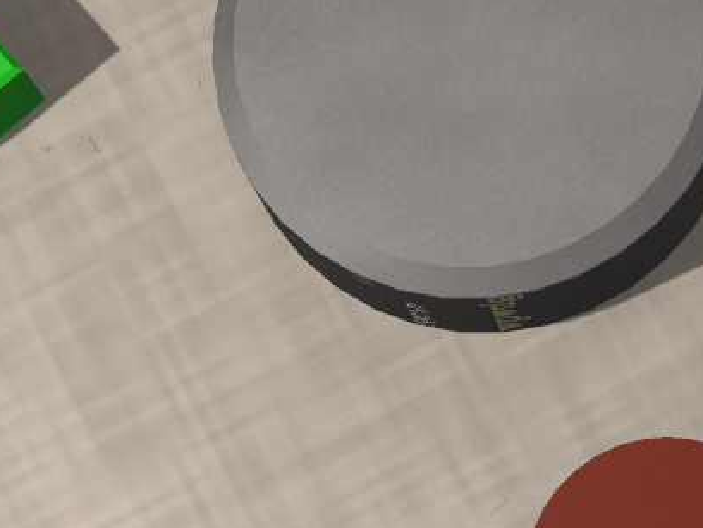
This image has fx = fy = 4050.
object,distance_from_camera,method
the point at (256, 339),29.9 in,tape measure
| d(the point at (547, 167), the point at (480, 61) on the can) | 0.9 in |
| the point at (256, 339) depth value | 29.9 in |
